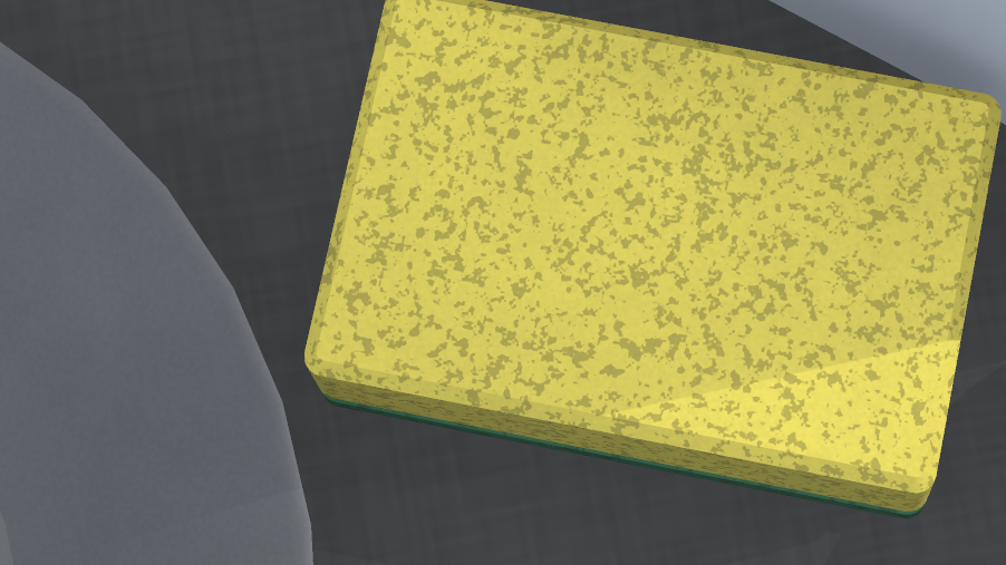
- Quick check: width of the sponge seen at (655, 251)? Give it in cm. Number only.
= 6.4
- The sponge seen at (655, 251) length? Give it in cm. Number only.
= 9.3
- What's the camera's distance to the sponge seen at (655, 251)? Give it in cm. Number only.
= 50.1
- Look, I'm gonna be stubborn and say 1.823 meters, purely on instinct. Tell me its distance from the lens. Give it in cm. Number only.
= 50.1
